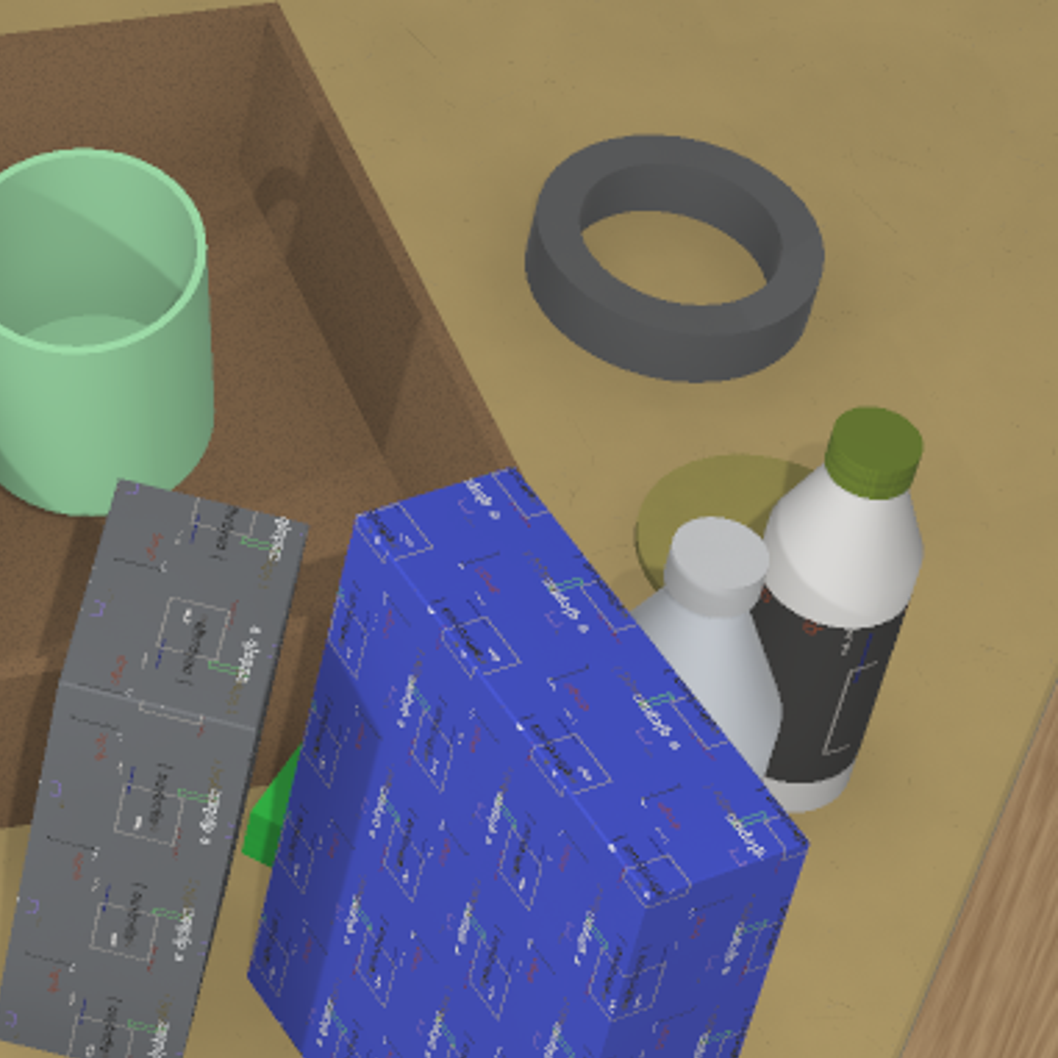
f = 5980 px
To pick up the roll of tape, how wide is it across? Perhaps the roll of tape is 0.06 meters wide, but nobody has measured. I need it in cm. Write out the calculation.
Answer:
Distance from the camera ≈ 218.0 cm
Edge pixels: (533, 216), (812, 300)
Size in pixels = √((812 - 533)² + (300 - 216)²) = 291 px
True size = distance from the camera × size in pixels / focal length = 218.0 × 291 / 5980 = 10.6 cm
